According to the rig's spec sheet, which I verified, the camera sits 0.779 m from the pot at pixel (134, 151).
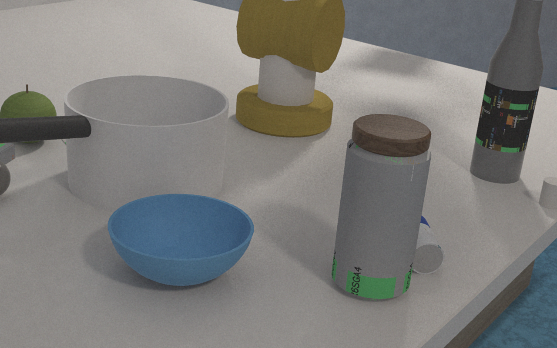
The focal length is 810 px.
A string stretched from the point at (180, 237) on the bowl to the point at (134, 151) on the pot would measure 0.098 m.
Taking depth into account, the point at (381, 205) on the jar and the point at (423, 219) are 0.138 m apart.
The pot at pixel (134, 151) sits 0.779 m from the camera.
